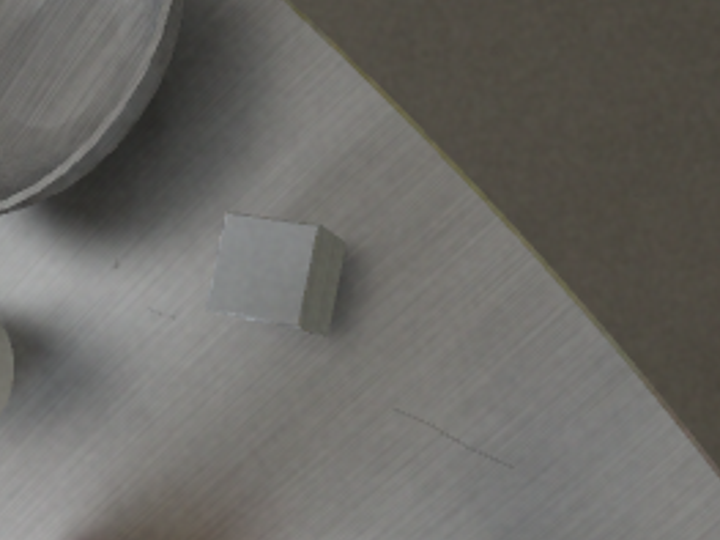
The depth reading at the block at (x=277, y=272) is 9.1 inches.
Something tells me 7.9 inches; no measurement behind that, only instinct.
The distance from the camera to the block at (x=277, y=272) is 9.1 inches.
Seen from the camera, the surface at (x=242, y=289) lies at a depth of 9.2 inches.
